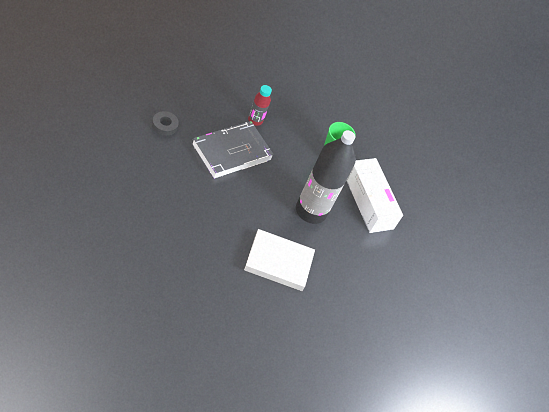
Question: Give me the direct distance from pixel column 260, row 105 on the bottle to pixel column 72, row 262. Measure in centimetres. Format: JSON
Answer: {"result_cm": 68}

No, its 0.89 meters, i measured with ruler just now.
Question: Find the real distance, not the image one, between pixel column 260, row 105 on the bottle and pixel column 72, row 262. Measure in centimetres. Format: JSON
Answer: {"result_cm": 89}

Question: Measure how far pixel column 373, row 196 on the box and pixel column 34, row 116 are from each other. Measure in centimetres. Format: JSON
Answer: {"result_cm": 120}

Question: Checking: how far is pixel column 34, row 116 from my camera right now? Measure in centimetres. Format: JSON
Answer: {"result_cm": 273}

